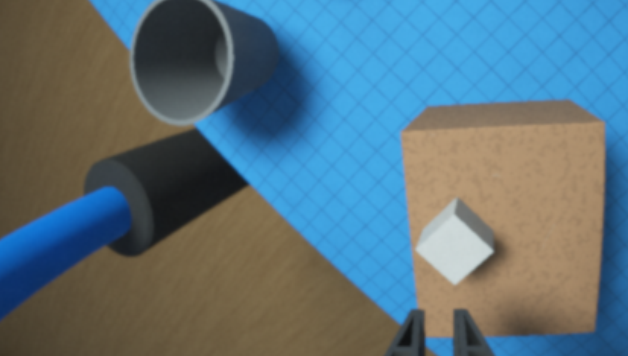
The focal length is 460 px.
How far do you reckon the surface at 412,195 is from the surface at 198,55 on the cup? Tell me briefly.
Estimated: 0.191 meters.
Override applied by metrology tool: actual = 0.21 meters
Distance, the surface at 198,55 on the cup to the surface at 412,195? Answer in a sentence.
You said it's 0.21 meters.
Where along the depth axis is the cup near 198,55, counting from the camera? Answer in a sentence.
The depth is 0.344 meters.
